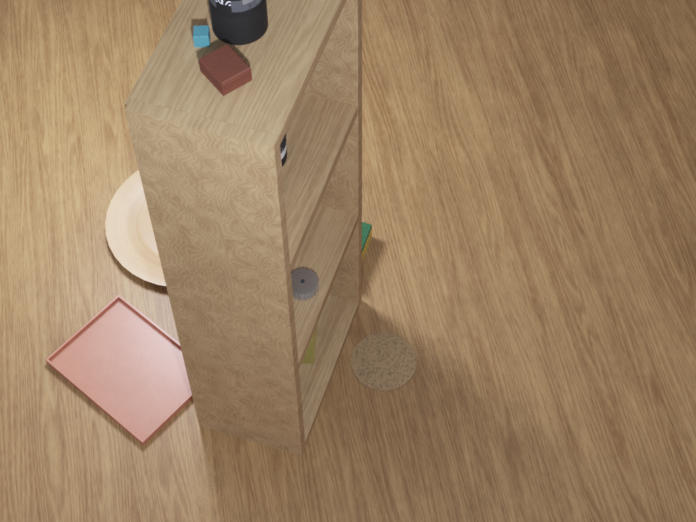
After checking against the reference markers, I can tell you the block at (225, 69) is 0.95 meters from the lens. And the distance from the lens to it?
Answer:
0.95 meters
